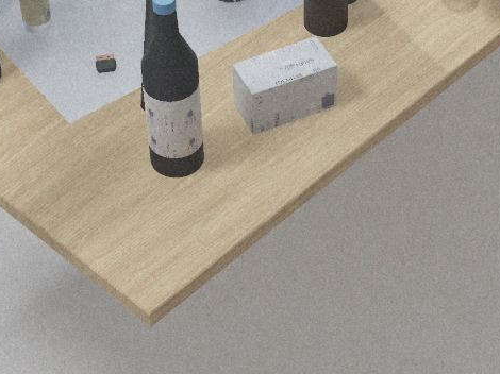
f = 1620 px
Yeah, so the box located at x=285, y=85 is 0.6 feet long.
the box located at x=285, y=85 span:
0.6 feet
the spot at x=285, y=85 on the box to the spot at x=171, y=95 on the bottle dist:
0.8 feet
